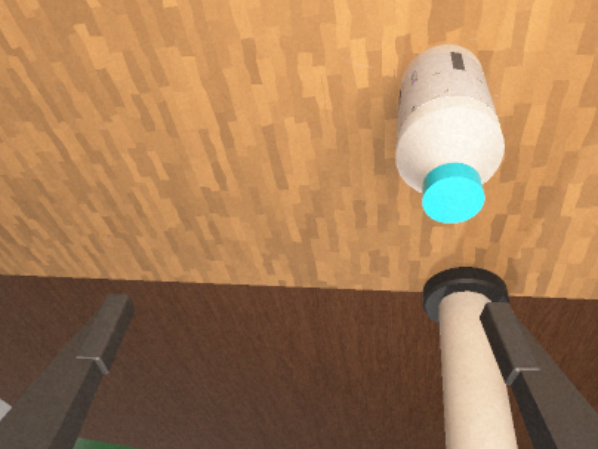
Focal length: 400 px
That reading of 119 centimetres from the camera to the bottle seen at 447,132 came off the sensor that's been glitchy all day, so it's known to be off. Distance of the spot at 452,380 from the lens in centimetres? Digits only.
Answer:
36
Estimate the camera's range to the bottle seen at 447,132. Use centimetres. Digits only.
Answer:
22
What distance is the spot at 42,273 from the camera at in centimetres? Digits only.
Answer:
61
